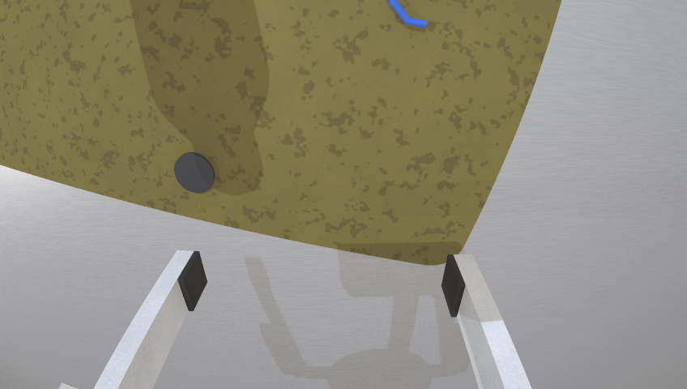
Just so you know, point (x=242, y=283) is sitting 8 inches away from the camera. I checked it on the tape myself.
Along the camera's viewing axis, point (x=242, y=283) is 8 inches out.
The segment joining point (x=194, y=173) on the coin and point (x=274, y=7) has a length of 3.5 inches.
